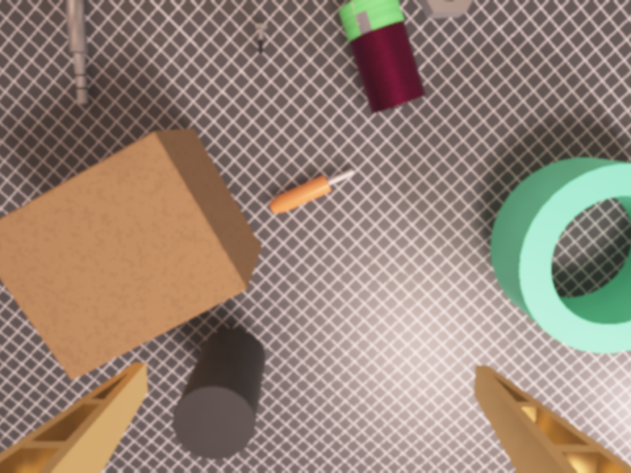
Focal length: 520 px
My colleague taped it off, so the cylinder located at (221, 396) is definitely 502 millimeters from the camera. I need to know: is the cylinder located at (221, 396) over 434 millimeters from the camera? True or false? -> true
